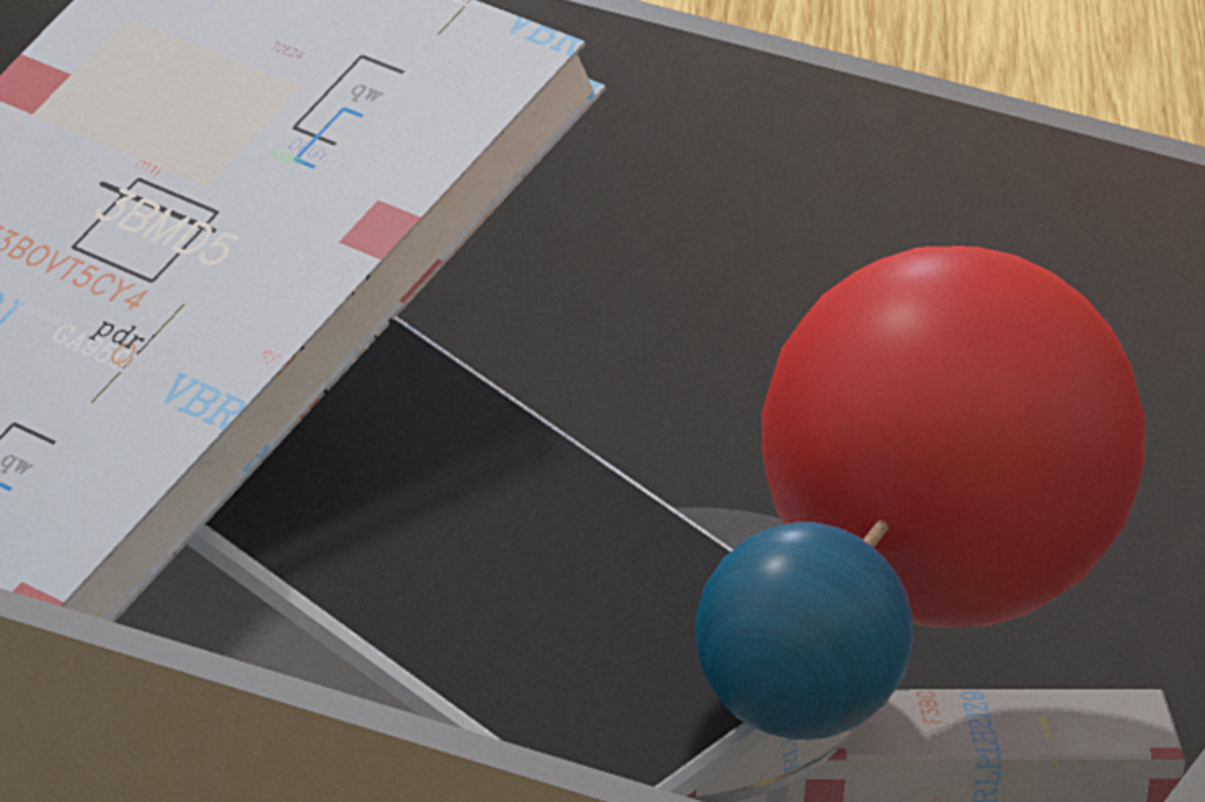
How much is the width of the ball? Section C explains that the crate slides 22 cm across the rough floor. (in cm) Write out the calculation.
Distance ~ 122.3 cm
Edge pixels: (697, 630), (912, 630)
Size in pixels = 912 - 697 = 215 px
Focal length ~ 6280 px
Real size = distance * size in pixels / focal length = 122.3 * 215 / 6280 = 4.2 cm
